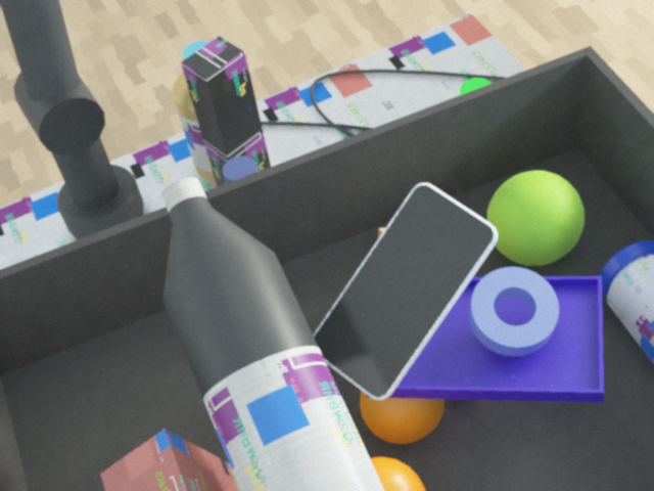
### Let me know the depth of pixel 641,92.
215.3cm

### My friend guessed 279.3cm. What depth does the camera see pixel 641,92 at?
215.3cm

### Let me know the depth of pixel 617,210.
96.1cm

